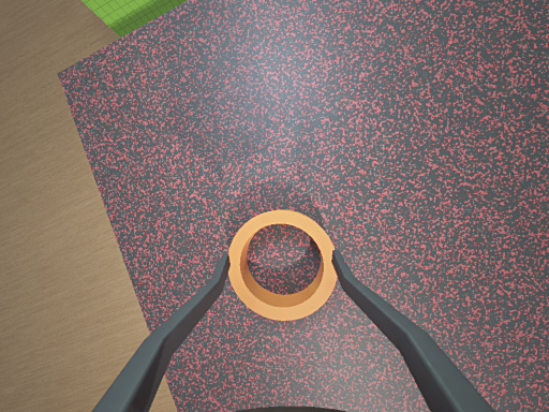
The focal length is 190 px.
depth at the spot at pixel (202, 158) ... 204 millimetres
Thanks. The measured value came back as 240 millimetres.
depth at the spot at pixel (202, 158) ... 240 millimetres
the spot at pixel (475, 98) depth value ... 202 millimetres
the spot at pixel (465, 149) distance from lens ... 204 millimetres
